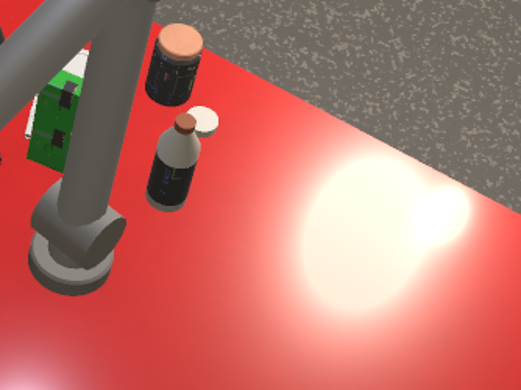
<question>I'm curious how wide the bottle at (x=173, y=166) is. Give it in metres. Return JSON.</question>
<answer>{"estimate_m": 0.06}</answer>
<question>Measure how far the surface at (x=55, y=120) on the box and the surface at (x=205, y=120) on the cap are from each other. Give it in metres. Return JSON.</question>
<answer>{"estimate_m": 0.28}</answer>
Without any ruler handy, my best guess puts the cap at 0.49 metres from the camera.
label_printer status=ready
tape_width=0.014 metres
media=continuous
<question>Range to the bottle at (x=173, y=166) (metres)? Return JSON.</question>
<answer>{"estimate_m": 2.83}</answer>
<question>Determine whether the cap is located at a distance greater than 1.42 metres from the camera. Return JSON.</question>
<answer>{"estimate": true}</answer>
